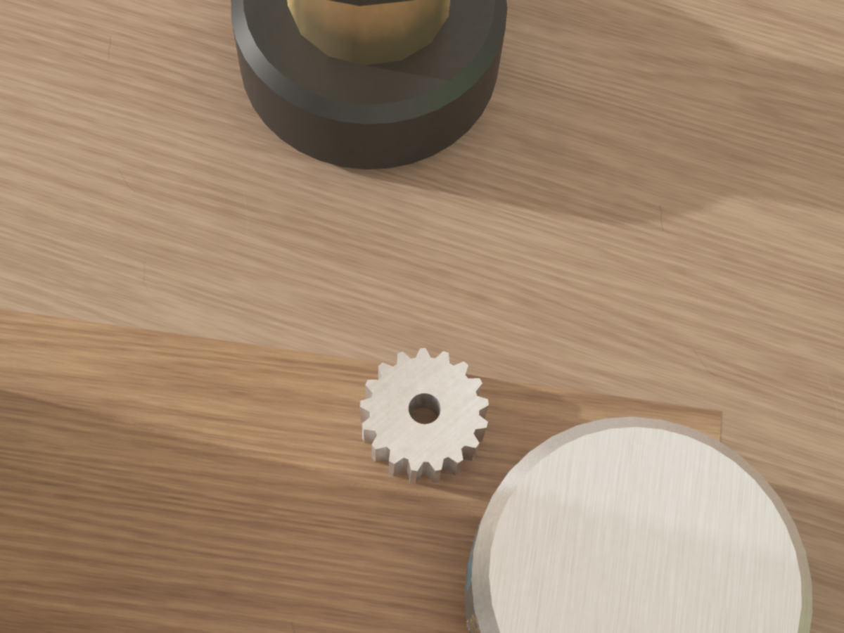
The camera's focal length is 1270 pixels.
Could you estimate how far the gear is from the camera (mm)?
Approximately 350 millimetres.
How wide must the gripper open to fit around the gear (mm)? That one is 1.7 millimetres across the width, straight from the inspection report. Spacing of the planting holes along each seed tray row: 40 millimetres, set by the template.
Roughly 35 millimetres. The 1.7 millimetres figure must have the wrong number or unit.
